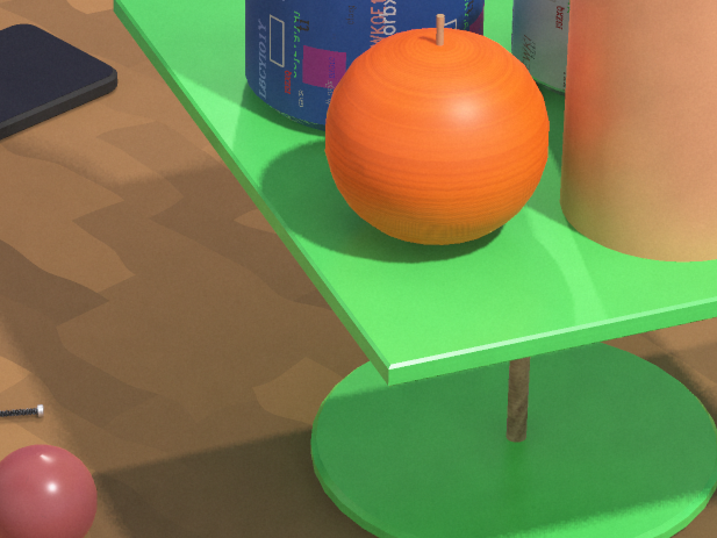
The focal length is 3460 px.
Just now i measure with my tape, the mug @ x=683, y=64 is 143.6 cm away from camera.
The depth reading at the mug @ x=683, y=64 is 143.6 cm.
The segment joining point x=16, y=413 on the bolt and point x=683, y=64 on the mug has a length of 44.4 cm.
